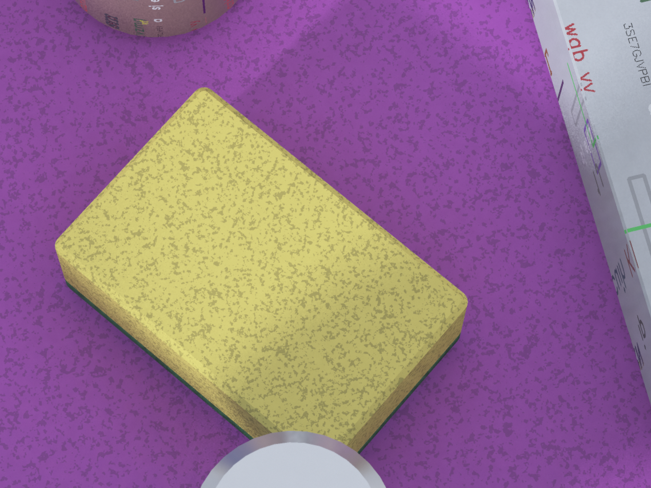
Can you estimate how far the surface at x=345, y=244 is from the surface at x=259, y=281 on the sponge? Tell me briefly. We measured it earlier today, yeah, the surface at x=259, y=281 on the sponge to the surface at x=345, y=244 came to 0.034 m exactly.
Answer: Using the given value, 0.034 m.
